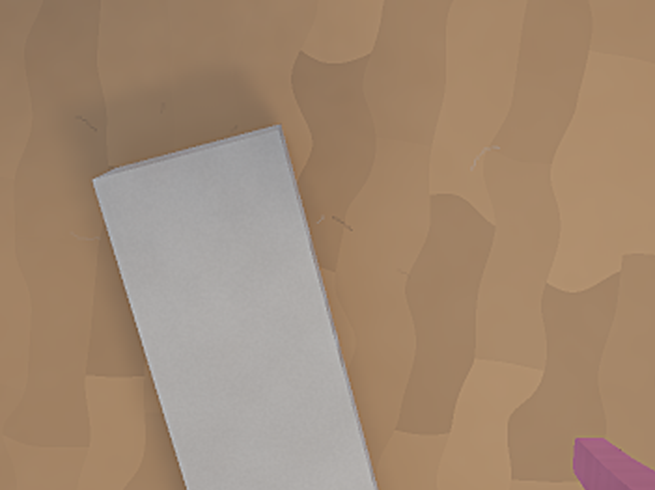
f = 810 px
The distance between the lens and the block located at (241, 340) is 182 mm.
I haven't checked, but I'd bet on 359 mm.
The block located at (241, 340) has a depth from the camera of 182 mm.
